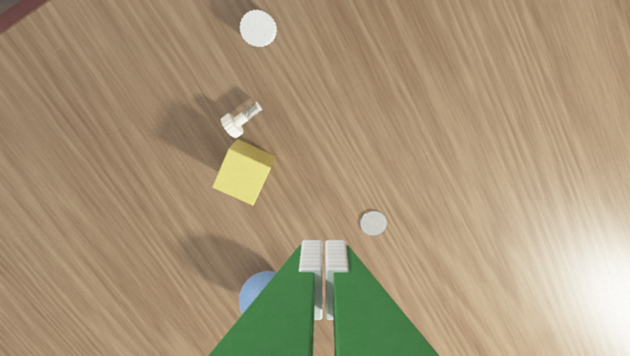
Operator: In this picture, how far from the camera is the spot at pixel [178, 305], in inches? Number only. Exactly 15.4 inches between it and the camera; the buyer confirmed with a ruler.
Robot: 15.4
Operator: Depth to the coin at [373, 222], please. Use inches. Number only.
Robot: 14.2
